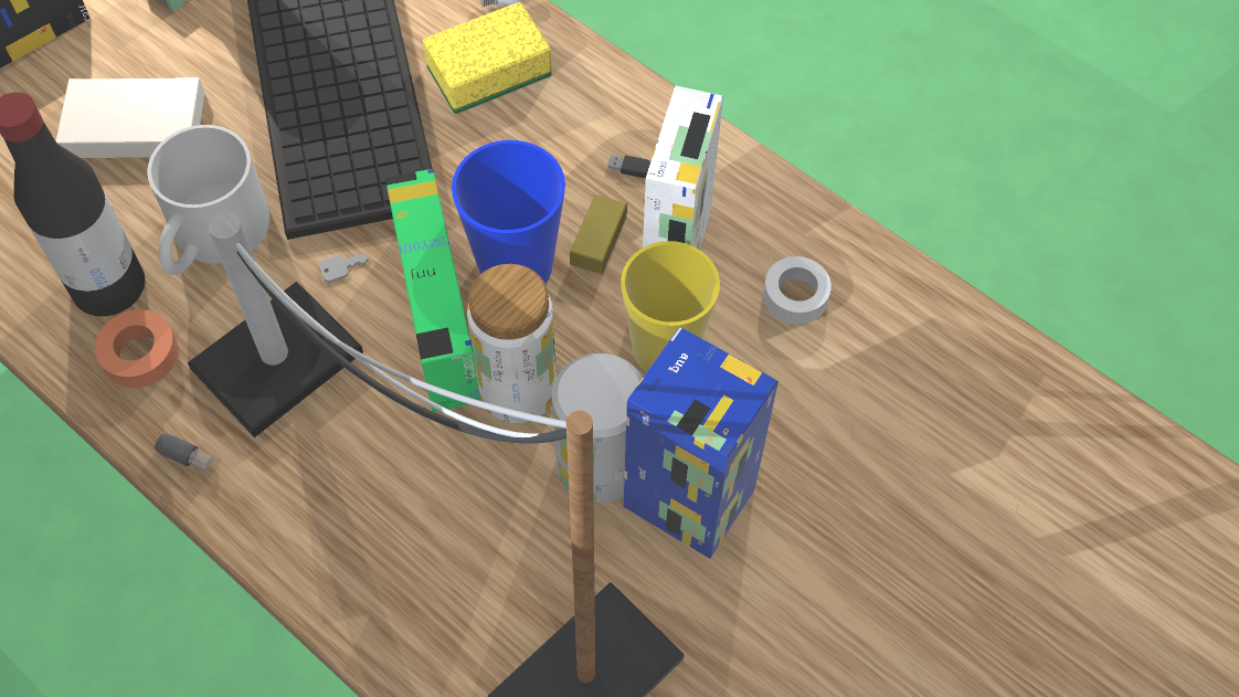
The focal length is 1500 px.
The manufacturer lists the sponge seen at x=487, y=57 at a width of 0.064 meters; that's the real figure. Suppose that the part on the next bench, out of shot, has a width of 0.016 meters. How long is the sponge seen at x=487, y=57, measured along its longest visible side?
approx. 0.091 meters
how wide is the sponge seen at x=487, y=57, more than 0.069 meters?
nope
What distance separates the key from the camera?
approx. 1.105 meters
